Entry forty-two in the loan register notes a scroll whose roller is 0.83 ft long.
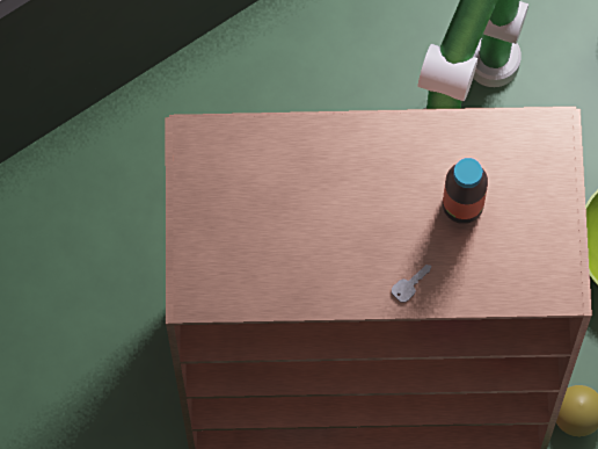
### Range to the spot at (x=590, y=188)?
The depth is 11.9 ft.

